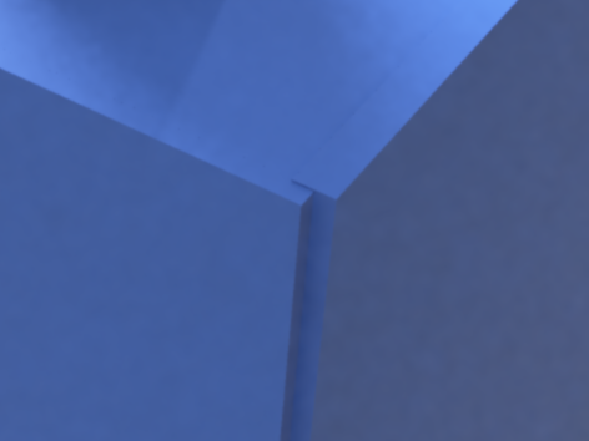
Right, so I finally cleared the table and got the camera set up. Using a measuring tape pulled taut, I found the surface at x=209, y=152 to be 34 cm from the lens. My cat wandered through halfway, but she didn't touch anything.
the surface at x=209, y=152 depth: 34 cm.
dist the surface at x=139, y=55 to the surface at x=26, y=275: 6.2 cm.
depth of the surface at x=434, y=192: 38.5 cm.
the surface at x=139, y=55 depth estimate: 36 cm.
